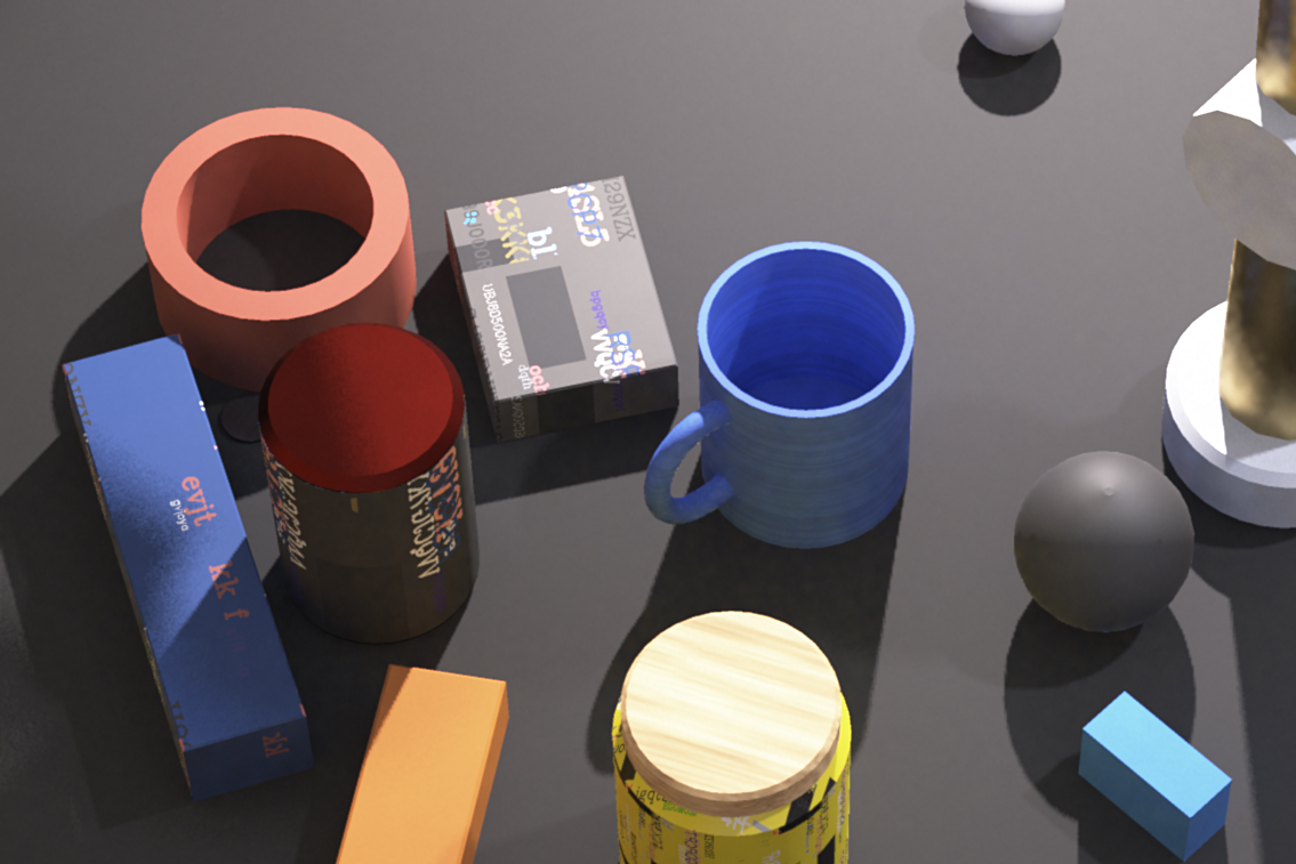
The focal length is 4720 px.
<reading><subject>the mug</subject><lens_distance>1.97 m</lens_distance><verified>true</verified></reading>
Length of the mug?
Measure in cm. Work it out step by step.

Depth ≈ 197.0 cm (from the question)
Edge pixels: (763, 540), (822, 243)
Size in pixels = sqrt((822 - 763)^2 + (540 - 243)^2) = 303 px
True size = depth * size in pixels / focal length = 197.0 * 303 / 4720 = 12.6 cm
